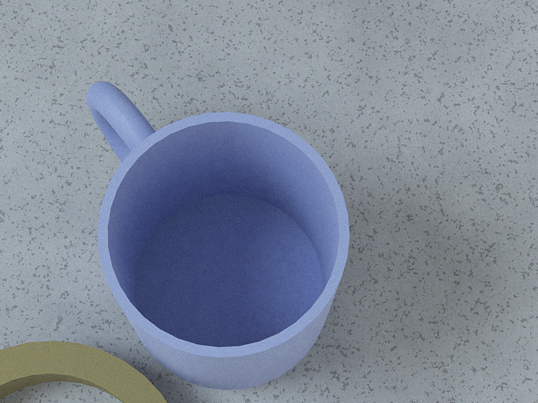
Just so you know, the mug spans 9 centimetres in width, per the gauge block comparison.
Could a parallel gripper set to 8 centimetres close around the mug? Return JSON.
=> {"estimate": false}
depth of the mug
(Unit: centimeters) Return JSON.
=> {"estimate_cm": 55}
